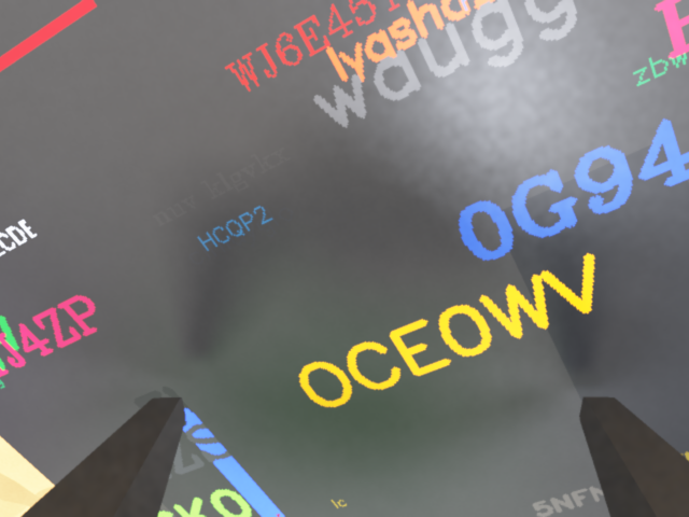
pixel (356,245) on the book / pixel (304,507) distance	8 centimetres
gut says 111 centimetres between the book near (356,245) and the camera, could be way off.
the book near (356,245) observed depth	11 centimetres
